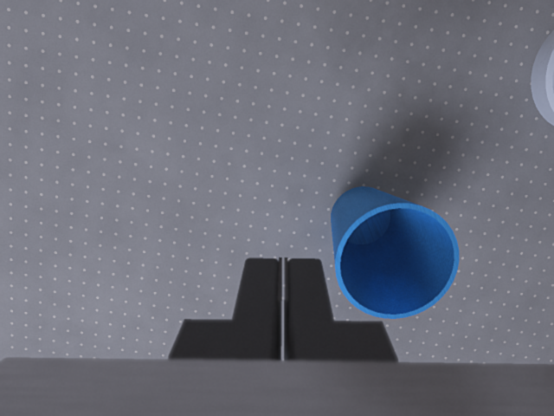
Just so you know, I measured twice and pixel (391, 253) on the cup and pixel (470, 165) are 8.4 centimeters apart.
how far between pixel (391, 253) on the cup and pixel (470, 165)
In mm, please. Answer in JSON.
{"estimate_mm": 84}
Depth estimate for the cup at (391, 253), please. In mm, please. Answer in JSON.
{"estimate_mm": 263}
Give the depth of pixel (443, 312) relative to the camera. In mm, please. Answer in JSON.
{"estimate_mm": 305}
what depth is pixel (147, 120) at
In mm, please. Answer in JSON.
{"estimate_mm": 266}
